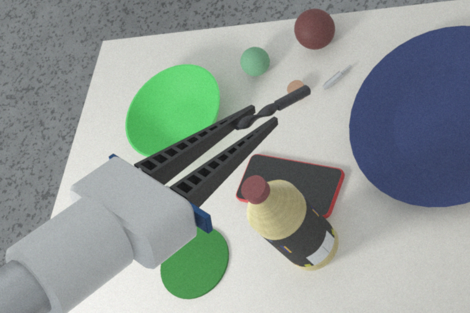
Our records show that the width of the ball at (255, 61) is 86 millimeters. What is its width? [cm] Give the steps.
True span ≈ 8.6 cm (given)
There's nothing to calculate: the width is 8.6 cm.
